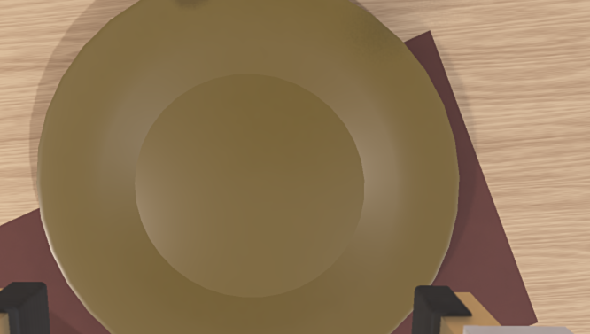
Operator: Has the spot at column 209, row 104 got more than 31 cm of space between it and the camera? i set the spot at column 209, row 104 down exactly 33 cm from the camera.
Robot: Yep.
